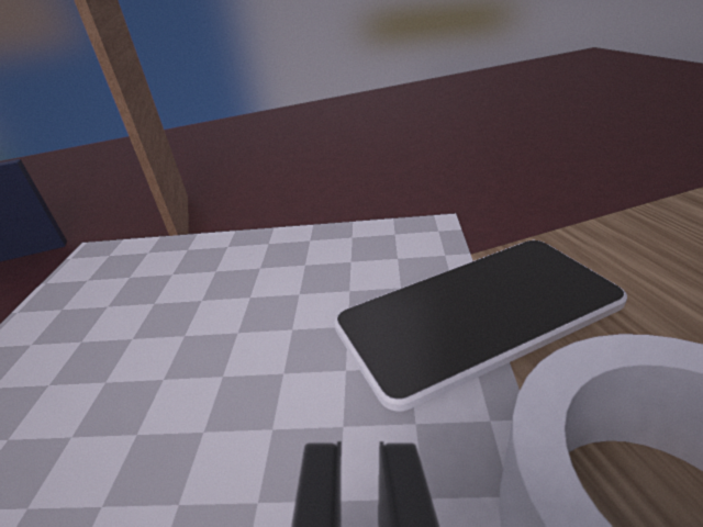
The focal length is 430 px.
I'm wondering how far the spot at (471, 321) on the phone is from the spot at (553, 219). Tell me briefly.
Close to 2049 millimetres.
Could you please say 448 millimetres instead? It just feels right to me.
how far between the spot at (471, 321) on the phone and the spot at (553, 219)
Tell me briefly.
Looks like 2049 millimetres.
